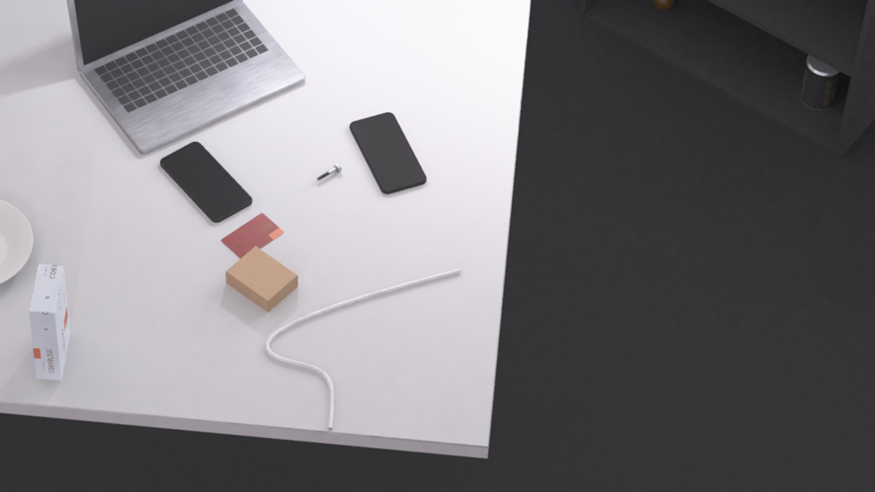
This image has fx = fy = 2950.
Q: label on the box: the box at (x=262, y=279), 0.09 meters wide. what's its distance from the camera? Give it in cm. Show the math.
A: Real span ~ 9.0 cm (from the question)
Edges: (237, 262), (286, 296)
Span in the image = sqrt((286 - 237)**2 + (296 - 262)**2) = 60 px
Depth = focal length * real span / span in the image = 2950 * 9.0 / 60 = 442.5 cm
